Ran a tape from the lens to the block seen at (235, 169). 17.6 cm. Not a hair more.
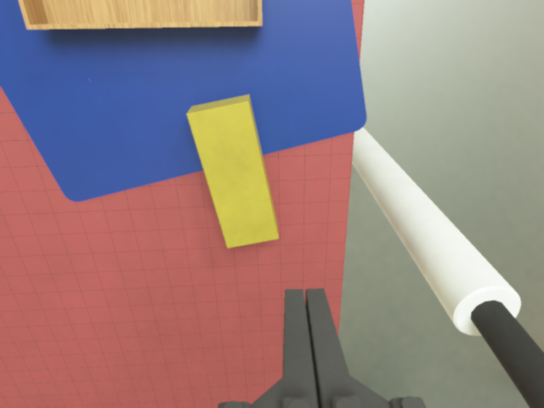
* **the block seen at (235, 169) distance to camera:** 17.6 cm
